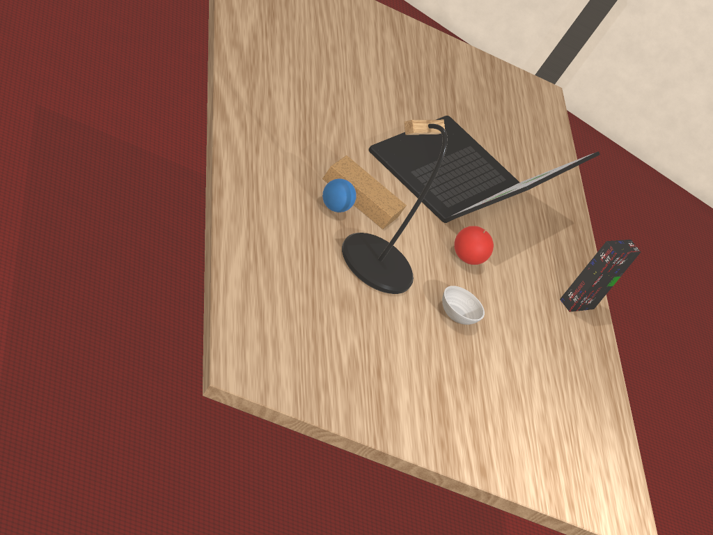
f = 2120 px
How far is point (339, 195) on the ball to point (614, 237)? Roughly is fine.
about 255cm
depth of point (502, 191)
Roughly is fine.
about 451cm
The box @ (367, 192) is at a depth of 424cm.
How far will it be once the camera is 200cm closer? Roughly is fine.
224cm
